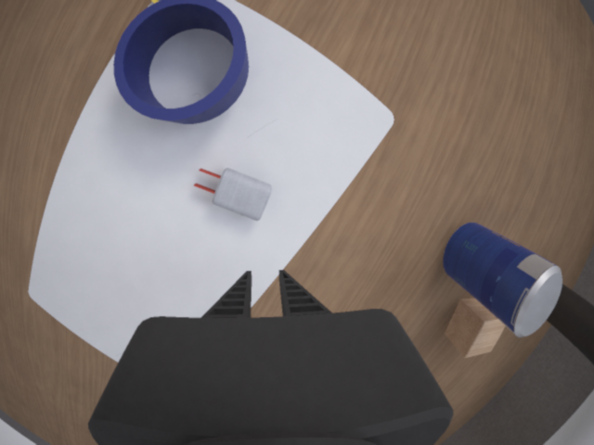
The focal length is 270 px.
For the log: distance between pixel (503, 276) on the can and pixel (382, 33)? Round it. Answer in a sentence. It comes to 9 inches.
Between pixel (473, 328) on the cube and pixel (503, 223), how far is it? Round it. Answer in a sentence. I'd say 5 inches.
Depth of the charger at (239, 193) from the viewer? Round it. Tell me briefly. 8 inches or so.
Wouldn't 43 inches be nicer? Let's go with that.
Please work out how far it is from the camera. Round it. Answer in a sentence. That's 8 inches.
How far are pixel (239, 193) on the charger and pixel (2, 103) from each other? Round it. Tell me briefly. Somewhere around 12 inches.
